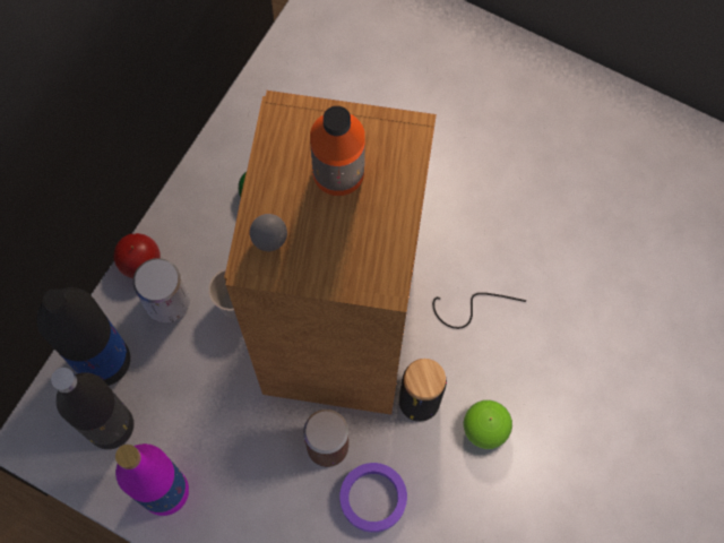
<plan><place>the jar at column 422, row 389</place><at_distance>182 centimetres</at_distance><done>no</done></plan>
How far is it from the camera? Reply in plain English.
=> The distance between the lens and the jar at column 422, row 389 is 161 centimetres.
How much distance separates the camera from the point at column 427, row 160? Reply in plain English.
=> The depth at the point at column 427, row 160 is 131 centimetres.
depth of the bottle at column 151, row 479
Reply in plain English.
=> The range from the camera to the bottle at column 151, row 479 is 150 centimetres.
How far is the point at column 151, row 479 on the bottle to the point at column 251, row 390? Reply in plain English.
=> Measured in 3D, the distance from the point at column 151, row 479 on the bottle to the point at column 251, row 390 is 30 centimetres.
